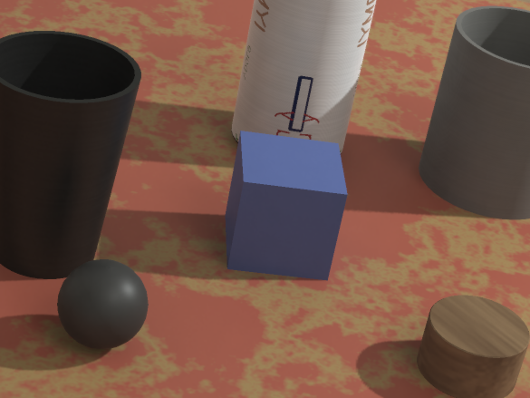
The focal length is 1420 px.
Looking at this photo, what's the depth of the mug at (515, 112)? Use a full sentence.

The range from the camera to the mug at (515, 112) is 30.4 inches.

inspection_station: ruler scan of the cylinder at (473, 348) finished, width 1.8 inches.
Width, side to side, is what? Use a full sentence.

In reality, the cylinder at (473, 348) is 1.8 inches wide.

